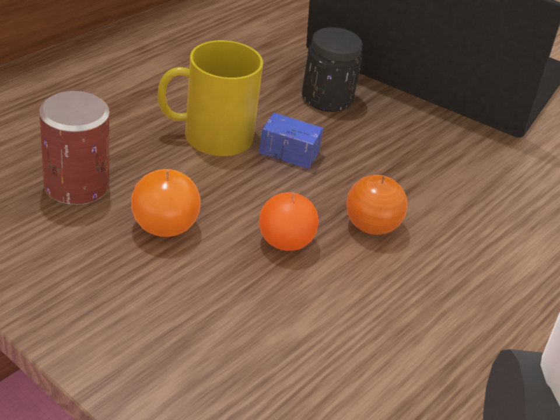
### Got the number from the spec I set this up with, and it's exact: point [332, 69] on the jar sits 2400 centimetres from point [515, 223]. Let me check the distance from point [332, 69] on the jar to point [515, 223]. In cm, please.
That 2400 centimetres doesn't fit this picture. I'd estimate 30.7 centimetres.

